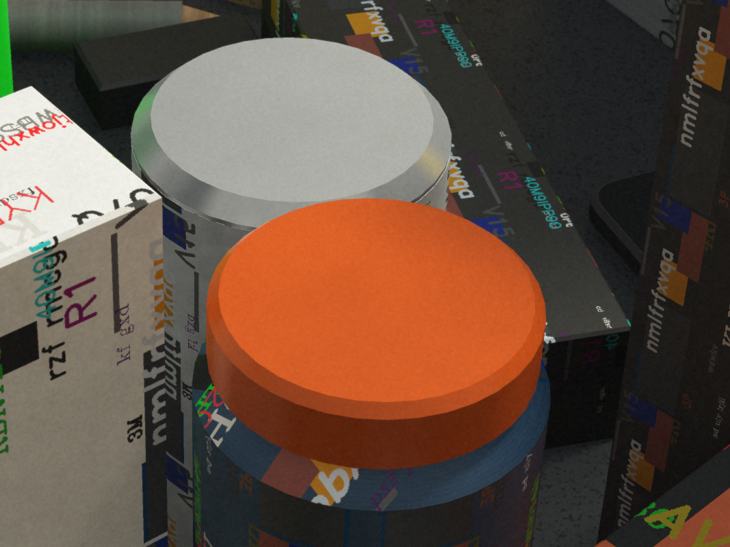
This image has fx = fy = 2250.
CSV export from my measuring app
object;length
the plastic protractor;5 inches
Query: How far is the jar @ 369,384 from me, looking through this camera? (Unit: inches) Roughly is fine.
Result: 14 inches
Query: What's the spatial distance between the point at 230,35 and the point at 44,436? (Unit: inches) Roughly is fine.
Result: 13 inches
